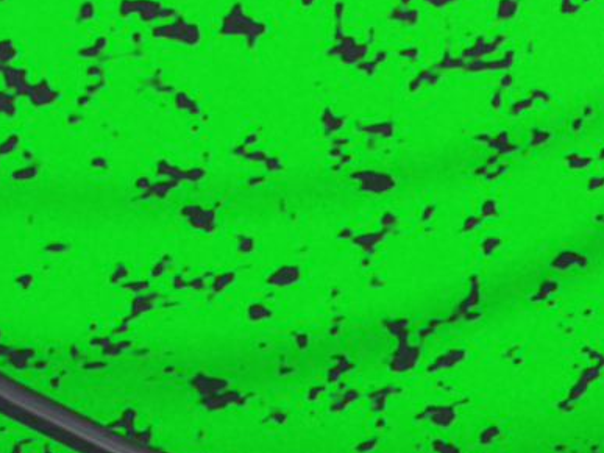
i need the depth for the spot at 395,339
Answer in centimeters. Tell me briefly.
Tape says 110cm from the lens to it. 110cm from the camera.
